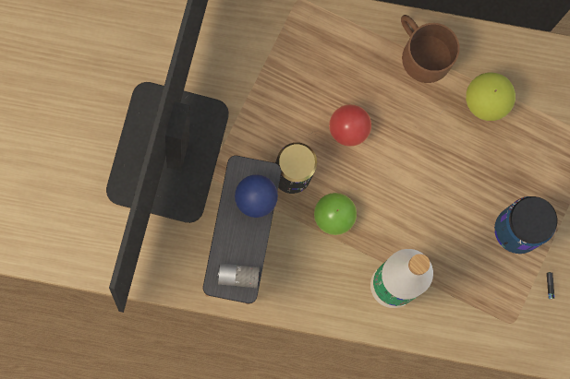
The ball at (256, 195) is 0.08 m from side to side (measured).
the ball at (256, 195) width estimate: 0.08 m
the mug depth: 3.31 m
